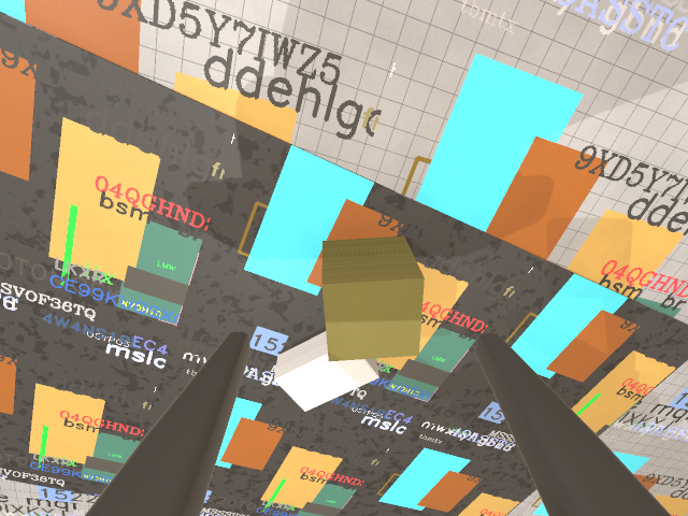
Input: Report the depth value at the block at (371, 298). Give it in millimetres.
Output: 158
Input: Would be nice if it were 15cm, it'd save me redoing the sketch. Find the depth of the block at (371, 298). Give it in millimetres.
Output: 158
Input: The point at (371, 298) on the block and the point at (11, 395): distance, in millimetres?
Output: 256
